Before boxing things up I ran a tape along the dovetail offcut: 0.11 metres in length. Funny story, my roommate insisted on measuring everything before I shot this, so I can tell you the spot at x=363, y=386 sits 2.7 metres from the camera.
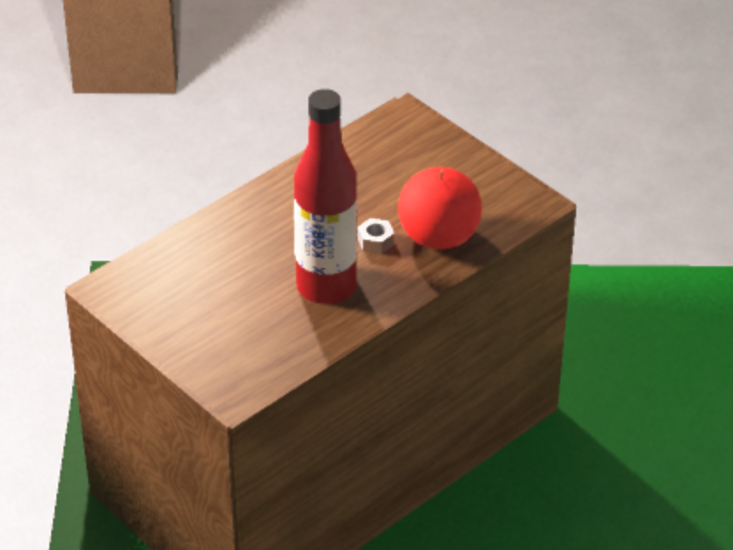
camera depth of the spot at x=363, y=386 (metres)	2.7
